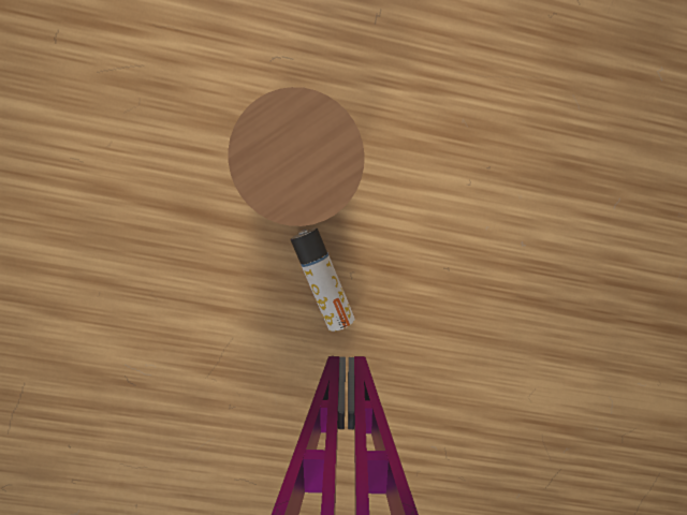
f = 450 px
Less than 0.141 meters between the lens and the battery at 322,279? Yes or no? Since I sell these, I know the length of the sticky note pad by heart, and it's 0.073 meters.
no
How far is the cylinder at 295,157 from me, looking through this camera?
0.153 meters.
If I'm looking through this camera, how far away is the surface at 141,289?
About 0.224 meters.
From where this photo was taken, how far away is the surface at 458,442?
Its depth is about 0.253 meters.
